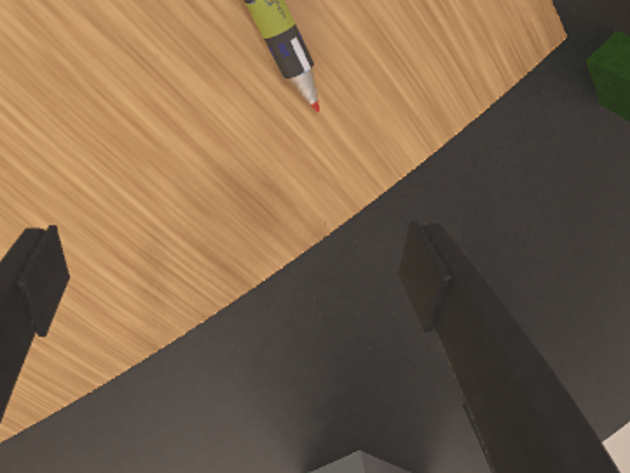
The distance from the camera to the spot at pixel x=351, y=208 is 0.242 m.
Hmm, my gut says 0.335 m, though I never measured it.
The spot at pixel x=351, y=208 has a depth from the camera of 0.242 m.
